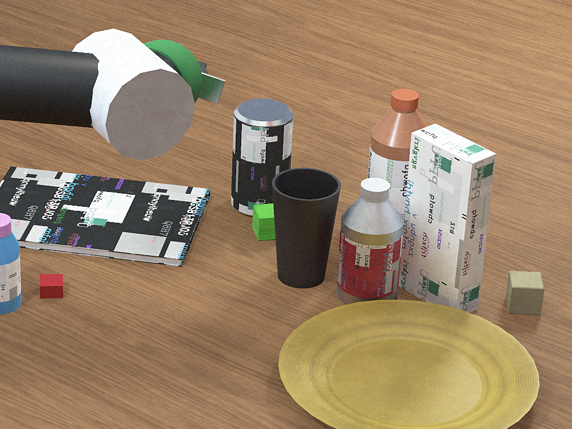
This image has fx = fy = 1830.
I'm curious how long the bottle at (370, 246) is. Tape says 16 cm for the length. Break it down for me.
Physical size = 16.0 cm, as given
No estimate is needed, so the answer is 16.0 cm.
